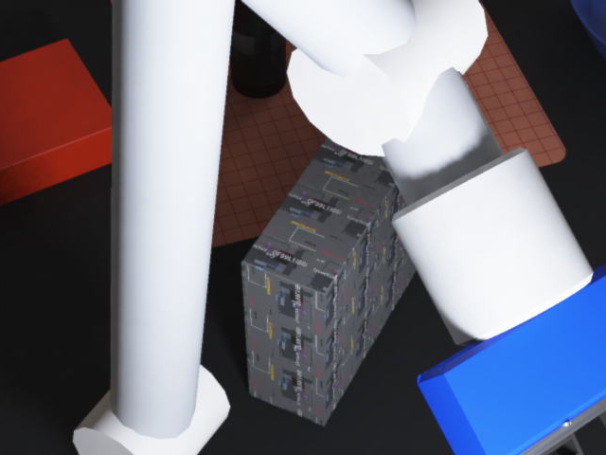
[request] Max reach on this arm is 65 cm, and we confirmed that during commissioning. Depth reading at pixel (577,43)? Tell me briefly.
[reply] Pixel (577,43) sits about 141.9 cm away.
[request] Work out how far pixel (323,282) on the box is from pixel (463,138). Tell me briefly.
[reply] About 32.4 cm.
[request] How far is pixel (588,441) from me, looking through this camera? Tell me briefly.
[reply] 115.1 cm, roughly.
